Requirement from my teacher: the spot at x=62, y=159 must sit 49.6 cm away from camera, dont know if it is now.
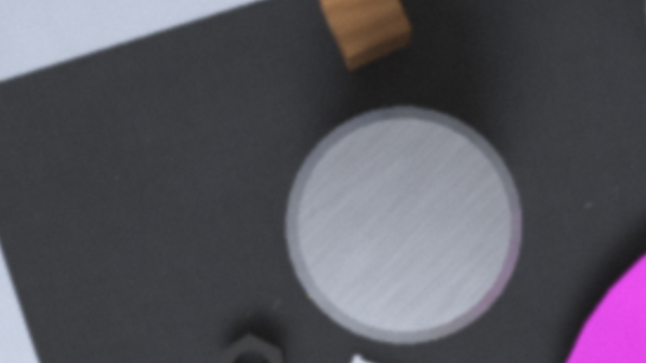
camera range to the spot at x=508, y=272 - 30.1 cm
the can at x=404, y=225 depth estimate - 30.1 cm
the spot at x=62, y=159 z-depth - 42.1 cm
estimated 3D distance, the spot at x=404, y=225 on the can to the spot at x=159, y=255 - 14.9 cm
